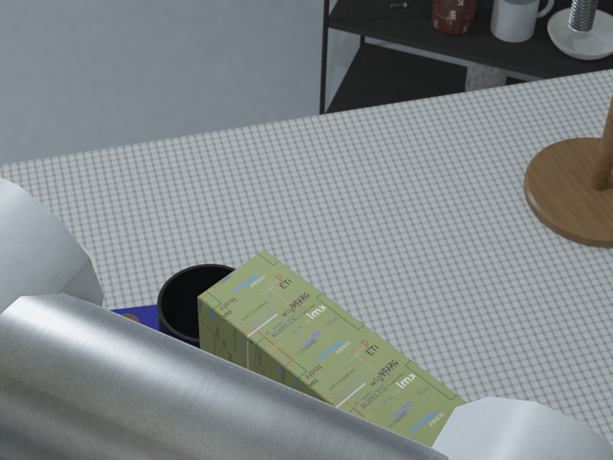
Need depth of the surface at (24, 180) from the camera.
It's 132.7 centimetres away.
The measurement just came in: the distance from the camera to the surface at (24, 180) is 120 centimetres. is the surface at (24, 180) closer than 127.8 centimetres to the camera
Yes.
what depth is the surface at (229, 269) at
The depth is 100.4 centimetres.
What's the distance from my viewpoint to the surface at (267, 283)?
The depth is 76.4 centimetres.
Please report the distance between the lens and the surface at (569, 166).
That's 121.2 centimetres.
